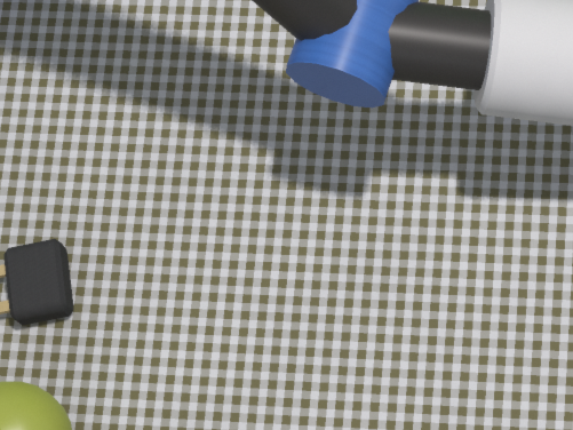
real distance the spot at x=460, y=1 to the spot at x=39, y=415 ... 0.349 m
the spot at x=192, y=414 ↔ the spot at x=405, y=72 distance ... 0.248 m
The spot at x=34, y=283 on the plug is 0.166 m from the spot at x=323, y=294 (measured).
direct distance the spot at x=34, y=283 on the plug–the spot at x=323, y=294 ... 0.166 m
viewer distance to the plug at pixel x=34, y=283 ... 1.21 m
